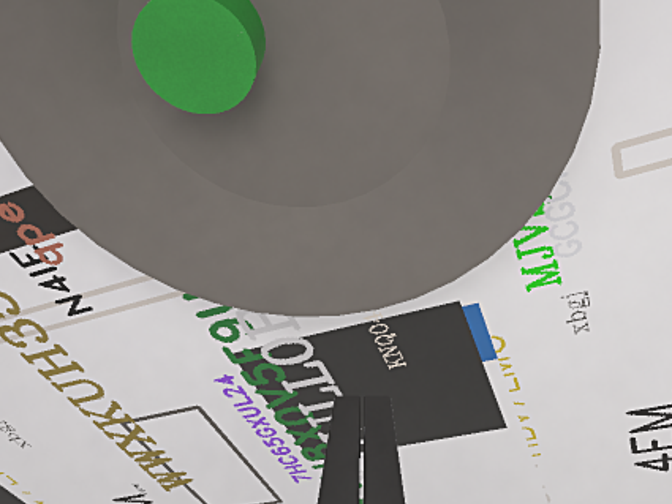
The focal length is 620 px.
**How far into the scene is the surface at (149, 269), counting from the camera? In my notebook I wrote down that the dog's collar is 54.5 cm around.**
Approximately 21.4 cm.

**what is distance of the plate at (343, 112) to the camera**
Approximately 18.9 cm.

